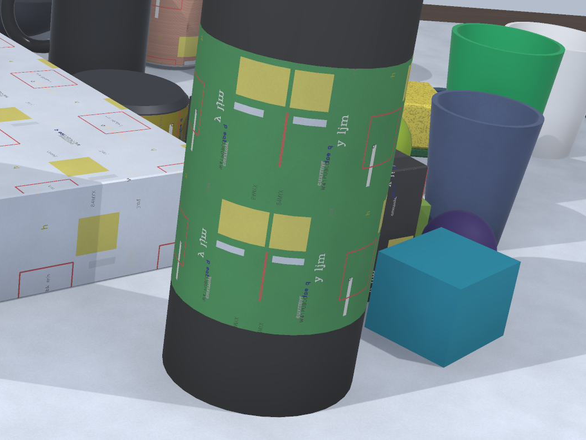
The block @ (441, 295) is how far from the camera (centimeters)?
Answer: 56
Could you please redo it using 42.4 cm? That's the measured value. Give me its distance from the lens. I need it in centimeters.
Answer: 42.4
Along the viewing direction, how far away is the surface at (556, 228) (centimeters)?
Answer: 57.5
